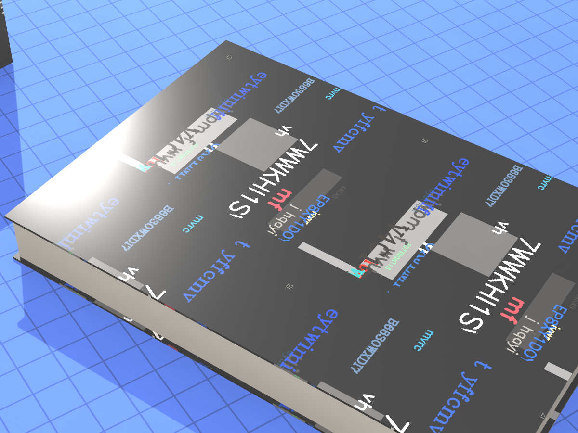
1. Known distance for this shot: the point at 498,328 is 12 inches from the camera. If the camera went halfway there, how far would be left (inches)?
6
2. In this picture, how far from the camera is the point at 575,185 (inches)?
14.7
